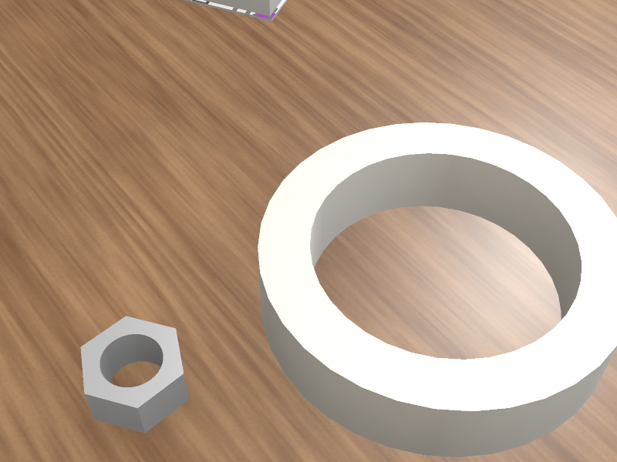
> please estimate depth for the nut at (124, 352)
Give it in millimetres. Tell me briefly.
That's 231 millimetres.
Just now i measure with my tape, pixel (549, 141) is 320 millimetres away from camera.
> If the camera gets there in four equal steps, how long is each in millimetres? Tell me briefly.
Going by the figure you gave, it's 80 millimetres.
